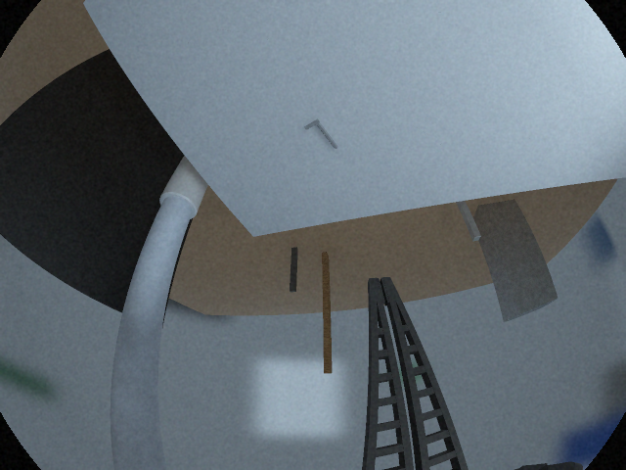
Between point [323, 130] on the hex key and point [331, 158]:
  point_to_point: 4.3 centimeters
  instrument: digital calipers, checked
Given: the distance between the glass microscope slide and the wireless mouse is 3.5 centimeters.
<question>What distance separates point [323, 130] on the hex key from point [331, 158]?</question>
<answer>4.3 centimeters</answer>
